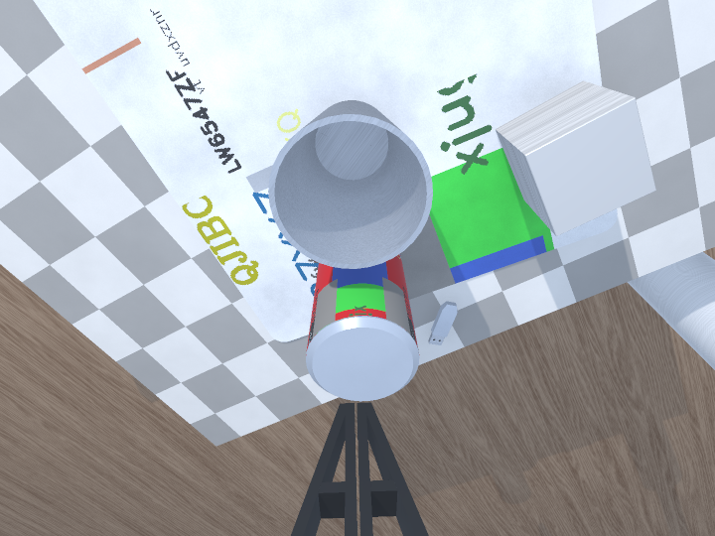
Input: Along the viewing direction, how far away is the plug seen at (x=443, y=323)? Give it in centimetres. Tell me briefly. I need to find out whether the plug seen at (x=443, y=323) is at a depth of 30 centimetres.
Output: Roughly 37.4 centimetres.
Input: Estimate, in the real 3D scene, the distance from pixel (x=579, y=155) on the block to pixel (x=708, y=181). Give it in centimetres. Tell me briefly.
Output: Straight line: 15.4 centimetres.
